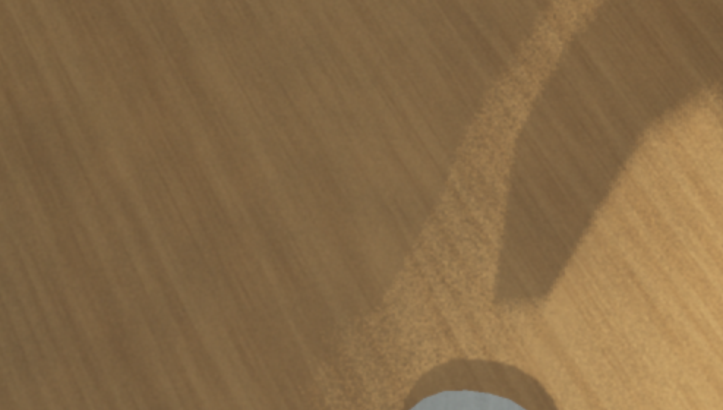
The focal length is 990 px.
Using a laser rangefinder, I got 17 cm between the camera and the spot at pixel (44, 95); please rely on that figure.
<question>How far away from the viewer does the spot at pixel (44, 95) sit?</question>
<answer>The answer is 17 cm.</answer>
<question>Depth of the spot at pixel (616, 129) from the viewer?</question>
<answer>The camera is 17.8 cm from the spot at pixel (616, 129).</answer>
